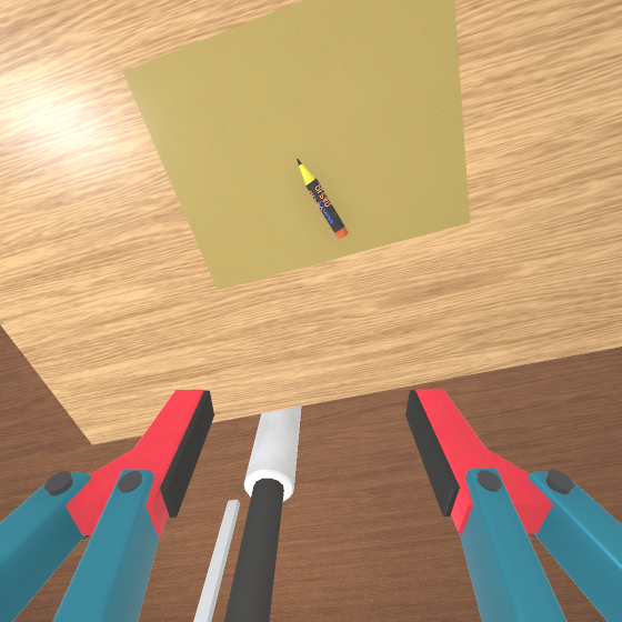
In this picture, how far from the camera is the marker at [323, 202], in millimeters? 348 mm
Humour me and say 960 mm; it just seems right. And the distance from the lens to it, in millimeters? 348 mm
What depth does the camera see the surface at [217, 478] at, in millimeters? 1600 mm
